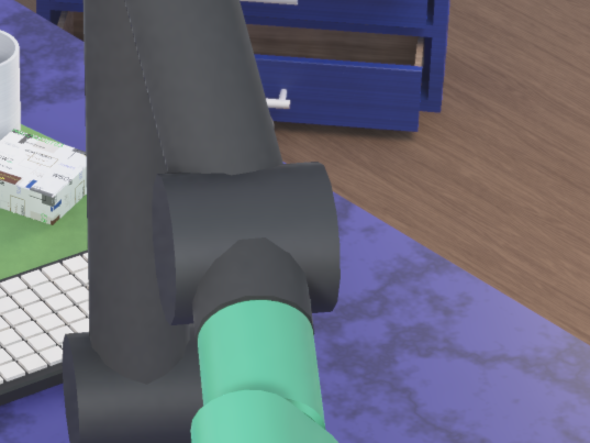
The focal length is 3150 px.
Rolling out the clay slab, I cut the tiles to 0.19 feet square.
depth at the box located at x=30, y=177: 8.4 feet.
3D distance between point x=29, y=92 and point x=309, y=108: 4.1 feet.
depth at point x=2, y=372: 7.8 feet.
